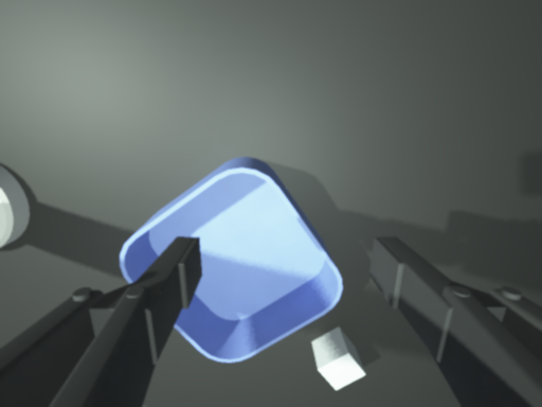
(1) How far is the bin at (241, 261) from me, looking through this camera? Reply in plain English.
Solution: About 26.6 centimetres.
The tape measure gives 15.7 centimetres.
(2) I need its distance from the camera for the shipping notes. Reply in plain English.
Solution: The depth is 15.7 centimetres.
